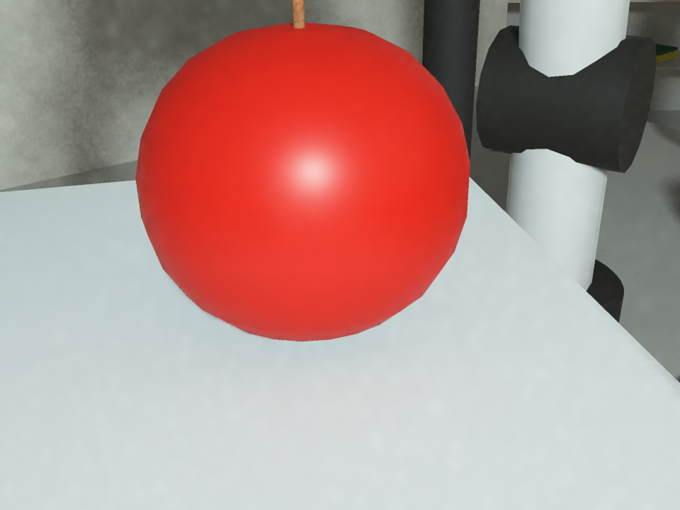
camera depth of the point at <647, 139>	1.063m.
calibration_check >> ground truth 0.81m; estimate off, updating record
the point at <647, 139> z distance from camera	0.81m.
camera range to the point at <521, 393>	0.121m.
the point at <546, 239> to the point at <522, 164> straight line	0.046m.
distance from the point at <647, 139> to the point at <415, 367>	0.763m.
